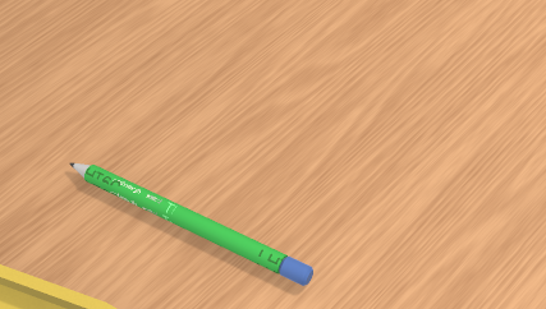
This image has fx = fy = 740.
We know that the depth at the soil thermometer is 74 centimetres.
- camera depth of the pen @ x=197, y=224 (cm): 28.2
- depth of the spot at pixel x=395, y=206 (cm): 28.8
